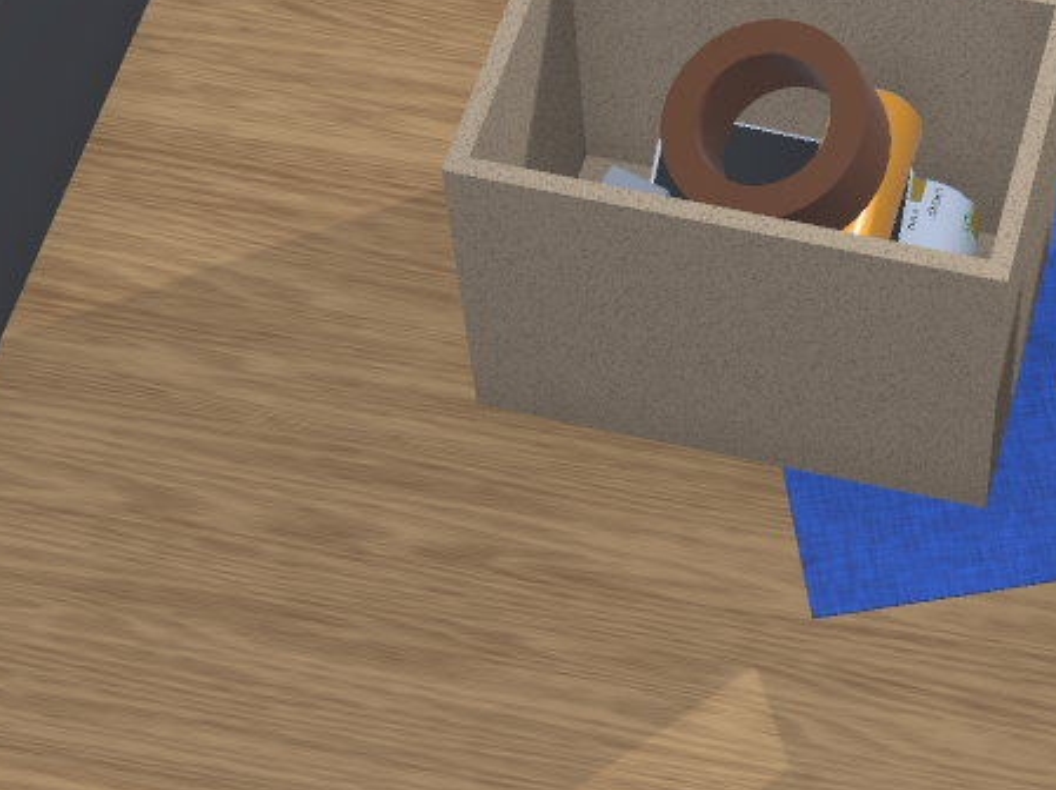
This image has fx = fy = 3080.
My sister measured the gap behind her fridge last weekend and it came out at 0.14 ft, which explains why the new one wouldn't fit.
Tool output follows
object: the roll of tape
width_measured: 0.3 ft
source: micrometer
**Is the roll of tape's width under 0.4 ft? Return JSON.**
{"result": true}

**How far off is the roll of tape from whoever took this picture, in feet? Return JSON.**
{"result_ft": 4.1}

